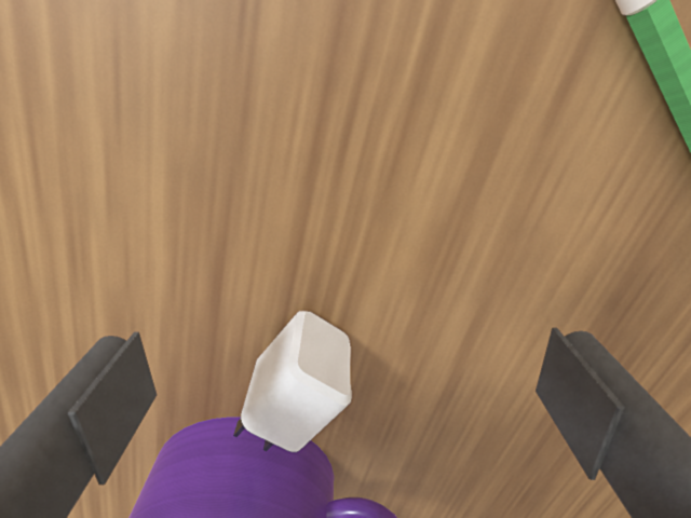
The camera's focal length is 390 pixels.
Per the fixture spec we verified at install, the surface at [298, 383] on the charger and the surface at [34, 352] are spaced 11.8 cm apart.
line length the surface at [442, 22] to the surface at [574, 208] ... 7.3 cm
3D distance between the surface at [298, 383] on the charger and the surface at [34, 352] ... 11.8 cm
